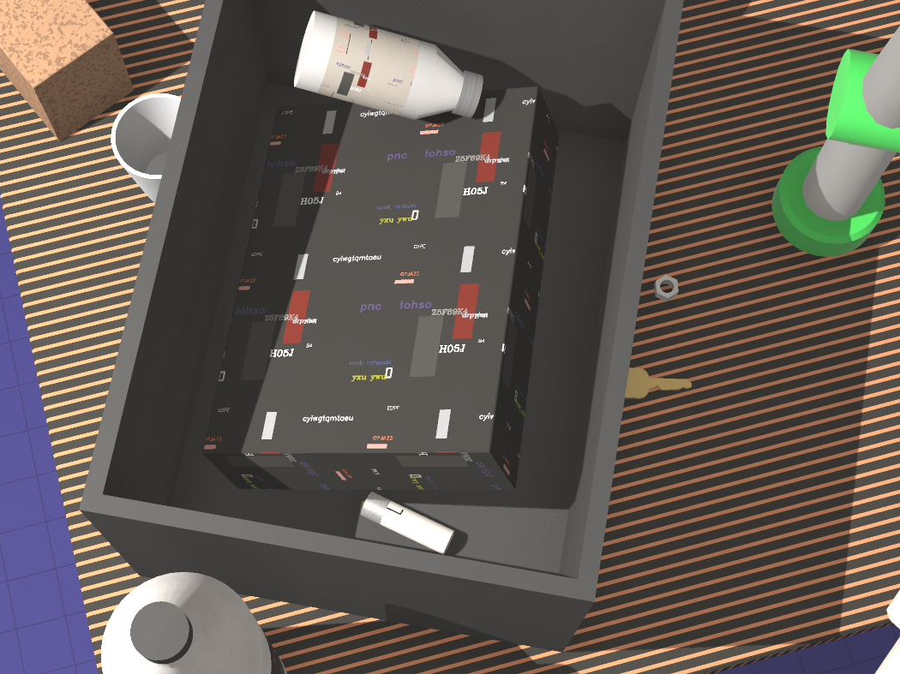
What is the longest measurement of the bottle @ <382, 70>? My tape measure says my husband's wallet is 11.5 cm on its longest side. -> 12.5 cm
